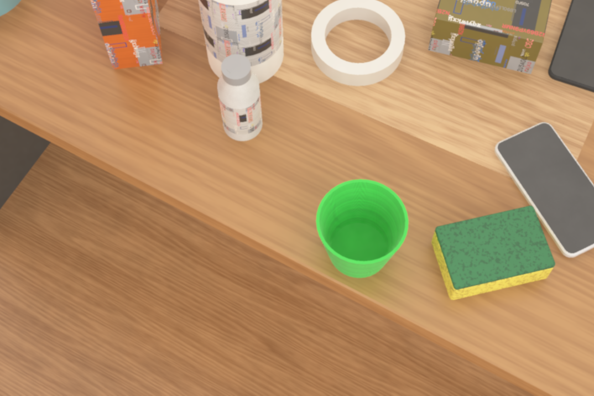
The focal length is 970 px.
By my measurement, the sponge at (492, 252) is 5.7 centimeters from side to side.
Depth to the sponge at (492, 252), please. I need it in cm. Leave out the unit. 74.4
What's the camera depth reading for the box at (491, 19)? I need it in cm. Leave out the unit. 81.9
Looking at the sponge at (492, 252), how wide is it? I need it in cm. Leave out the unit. 5.7
